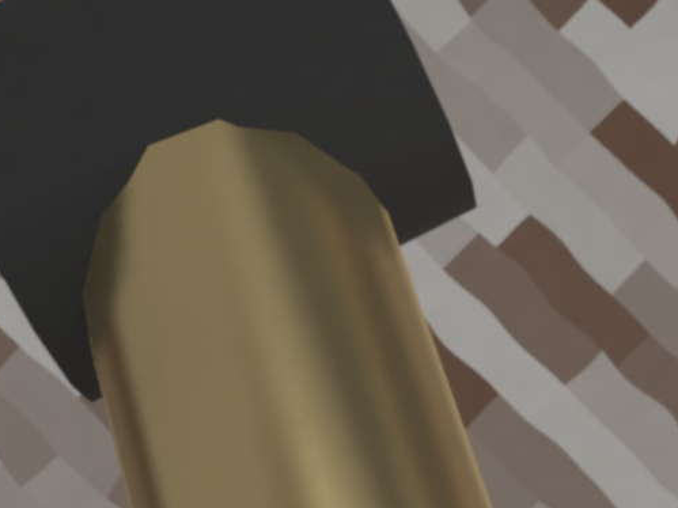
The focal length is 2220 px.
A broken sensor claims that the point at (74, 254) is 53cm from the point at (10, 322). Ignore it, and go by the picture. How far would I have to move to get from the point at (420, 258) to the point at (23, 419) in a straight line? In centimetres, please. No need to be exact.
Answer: About 17cm apart.
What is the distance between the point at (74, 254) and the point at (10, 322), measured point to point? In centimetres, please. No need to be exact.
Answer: It's about 45cm.
